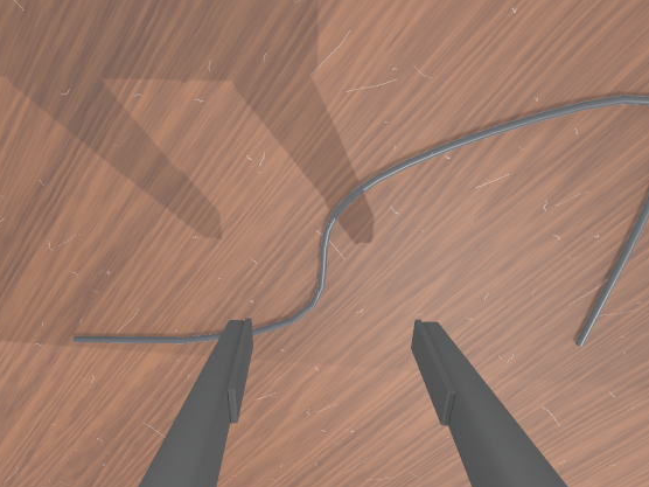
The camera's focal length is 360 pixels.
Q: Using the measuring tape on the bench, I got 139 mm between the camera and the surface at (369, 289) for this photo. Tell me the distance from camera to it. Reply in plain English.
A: 139 mm, as you mentioned.
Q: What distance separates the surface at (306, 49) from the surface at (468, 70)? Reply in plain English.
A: Straight line: 50 mm.
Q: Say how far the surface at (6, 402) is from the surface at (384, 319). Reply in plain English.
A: It comes to 180 mm.
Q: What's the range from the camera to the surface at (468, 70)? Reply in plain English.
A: The depth is 109 mm.
